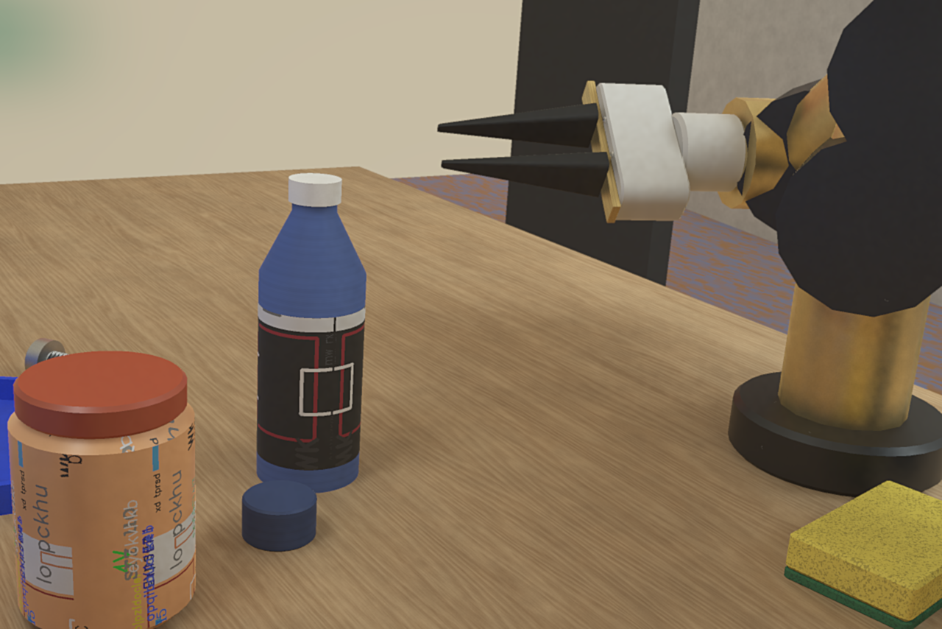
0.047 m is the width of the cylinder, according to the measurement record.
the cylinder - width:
0.047 m
